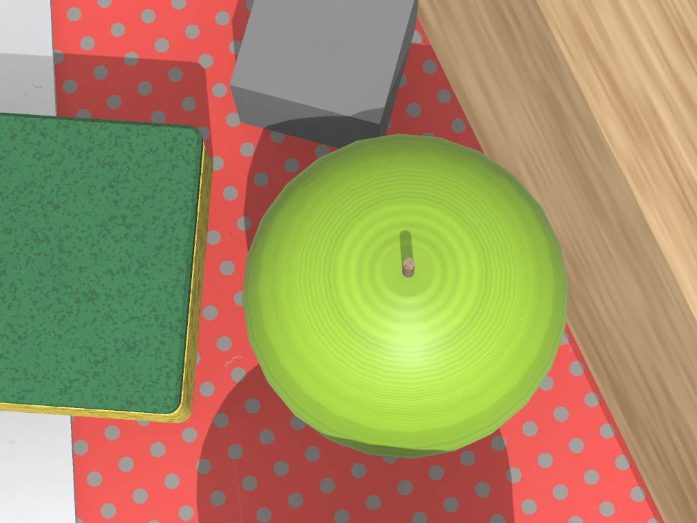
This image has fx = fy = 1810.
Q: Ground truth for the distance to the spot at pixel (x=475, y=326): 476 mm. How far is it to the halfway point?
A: 238 mm
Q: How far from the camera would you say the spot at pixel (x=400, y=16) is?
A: 527 mm
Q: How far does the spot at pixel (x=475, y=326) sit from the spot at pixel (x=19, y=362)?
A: 132 mm
